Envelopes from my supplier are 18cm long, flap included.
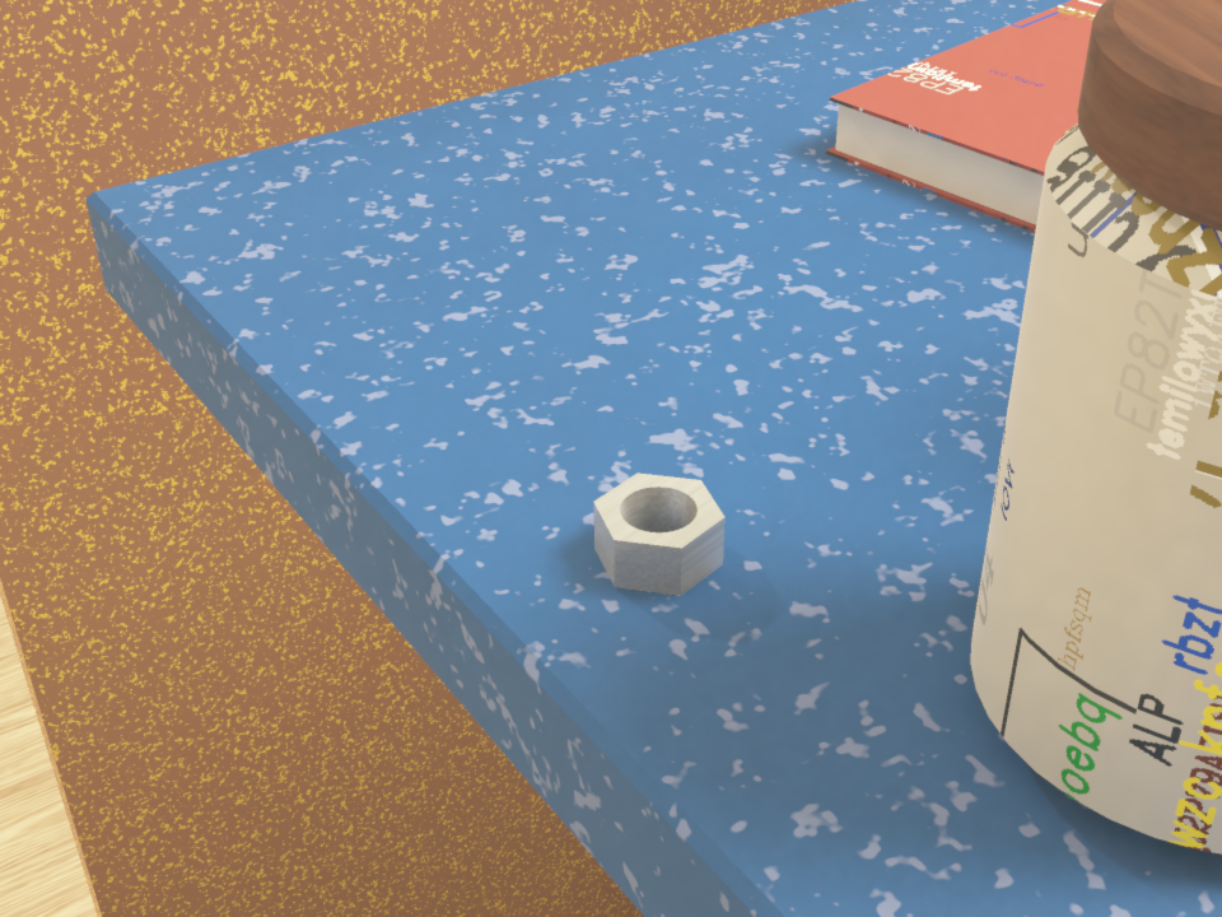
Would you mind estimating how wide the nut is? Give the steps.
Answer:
Distance from the camera: about 25.7 cm
Opposite edges: (595, 534), (723, 534)
Span in pixels = 723 - 595 = 128 px
Focal length: about 1550 px
Physical span = distance from the camera * span in pixels / focal length = 25.7 * 128 / 1550 = 2.1 cm
